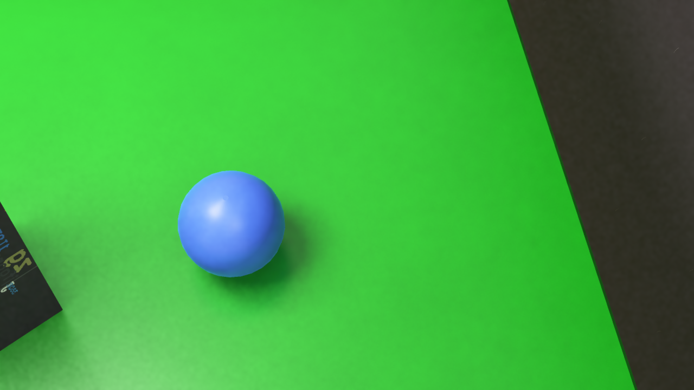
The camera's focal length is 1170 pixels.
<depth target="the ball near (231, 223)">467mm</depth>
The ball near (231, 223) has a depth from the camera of 467mm.
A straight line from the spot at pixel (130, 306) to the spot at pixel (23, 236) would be 61mm long.
